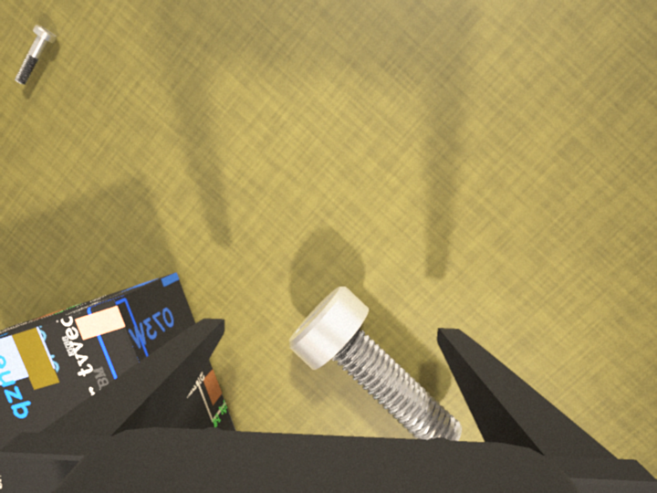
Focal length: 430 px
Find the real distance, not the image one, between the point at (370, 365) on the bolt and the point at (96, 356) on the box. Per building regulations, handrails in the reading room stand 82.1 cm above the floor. 9.2 cm.
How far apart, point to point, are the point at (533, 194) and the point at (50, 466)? 15.8 cm.
